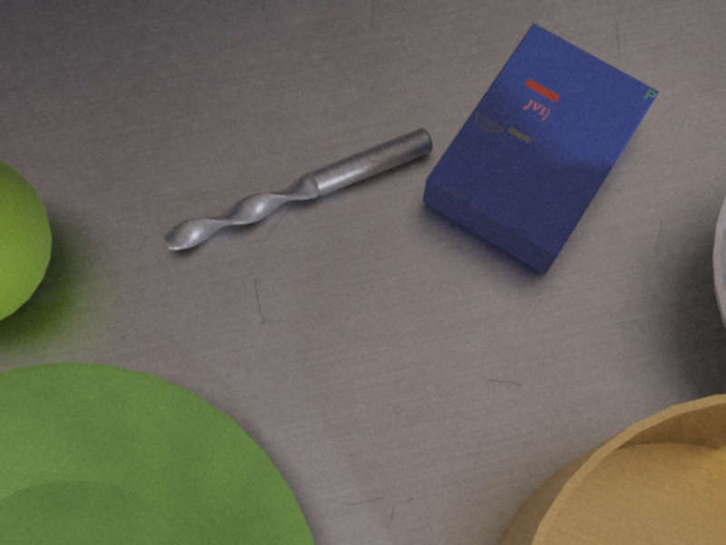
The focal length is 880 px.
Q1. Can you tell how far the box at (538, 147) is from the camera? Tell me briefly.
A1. About 15.3 inches from the camera.

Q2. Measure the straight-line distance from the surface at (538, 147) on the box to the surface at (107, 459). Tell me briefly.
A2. It's about 8.9 inches.

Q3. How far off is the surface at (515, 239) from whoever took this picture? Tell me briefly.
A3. It's about 15.1 inches away.

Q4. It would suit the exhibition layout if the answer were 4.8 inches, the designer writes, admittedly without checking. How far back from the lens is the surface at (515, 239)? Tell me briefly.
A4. 15.1 inches or so.

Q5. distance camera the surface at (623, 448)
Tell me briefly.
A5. 14.6 inches.

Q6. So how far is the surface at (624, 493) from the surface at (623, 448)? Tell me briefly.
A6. I'd say 0.7 inches.

